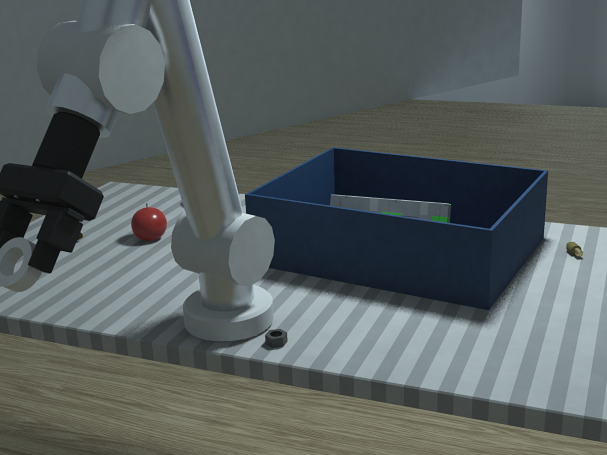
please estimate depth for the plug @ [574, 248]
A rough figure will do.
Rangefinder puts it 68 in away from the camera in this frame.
68 in
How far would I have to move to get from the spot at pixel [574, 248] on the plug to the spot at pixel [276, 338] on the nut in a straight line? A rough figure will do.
28 in
